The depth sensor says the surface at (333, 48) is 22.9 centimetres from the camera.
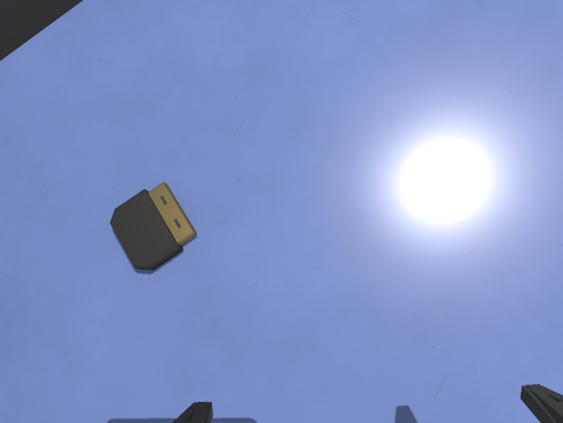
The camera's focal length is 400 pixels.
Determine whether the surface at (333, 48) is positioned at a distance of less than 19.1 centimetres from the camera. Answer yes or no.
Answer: no
